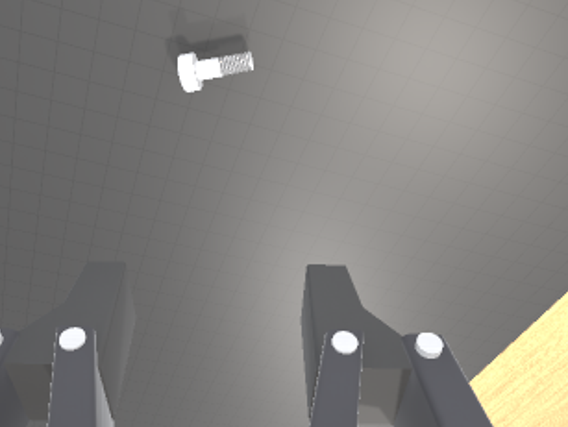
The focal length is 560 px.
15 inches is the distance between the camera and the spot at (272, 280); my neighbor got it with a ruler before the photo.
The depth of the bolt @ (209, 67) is 10.1 inches.
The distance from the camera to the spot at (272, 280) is 15 inches.
